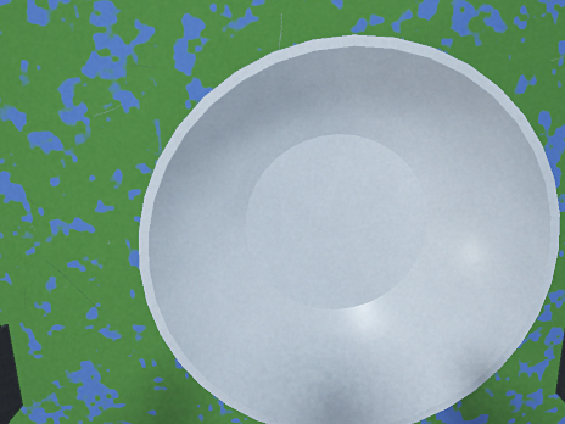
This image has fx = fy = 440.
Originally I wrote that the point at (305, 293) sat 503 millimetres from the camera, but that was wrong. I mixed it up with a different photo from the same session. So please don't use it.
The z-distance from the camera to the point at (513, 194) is 150 millimetres.
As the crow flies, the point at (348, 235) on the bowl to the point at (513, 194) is 61 millimetres.
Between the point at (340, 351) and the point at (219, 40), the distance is 129 millimetres.
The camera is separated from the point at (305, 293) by 183 millimetres.
